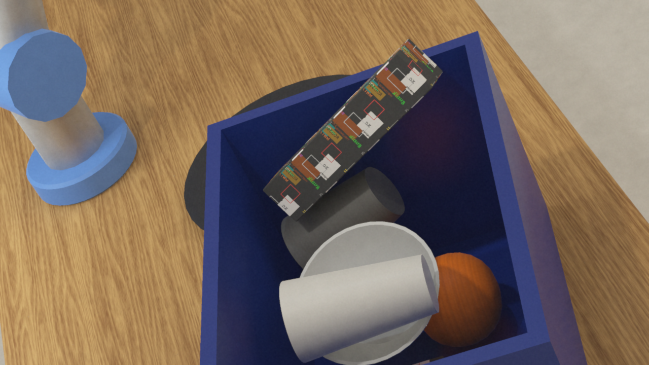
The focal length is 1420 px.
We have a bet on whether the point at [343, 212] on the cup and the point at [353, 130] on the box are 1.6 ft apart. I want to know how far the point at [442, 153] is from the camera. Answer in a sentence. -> Along the camera's viewing axis, the point at [442, 153] is 4.3 ft out.
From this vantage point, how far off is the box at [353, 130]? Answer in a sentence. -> Seen from the camera, the box at [353, 130] lies at a depth of 4 ft.
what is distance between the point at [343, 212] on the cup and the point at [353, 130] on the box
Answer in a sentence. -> Going straight from the point at [343, 212] on the cup to the point at [353, 130] on the box covers 0.3 ft.
